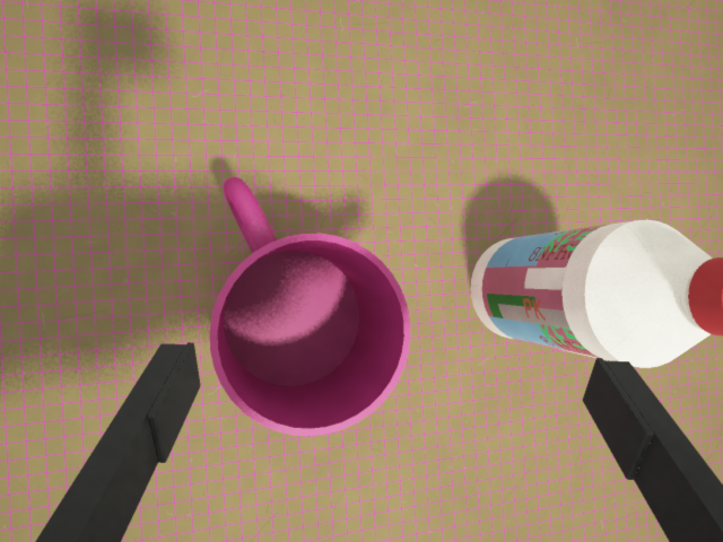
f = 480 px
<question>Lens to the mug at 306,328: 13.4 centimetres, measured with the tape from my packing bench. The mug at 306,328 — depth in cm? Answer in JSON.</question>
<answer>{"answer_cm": 13.4}</answer>
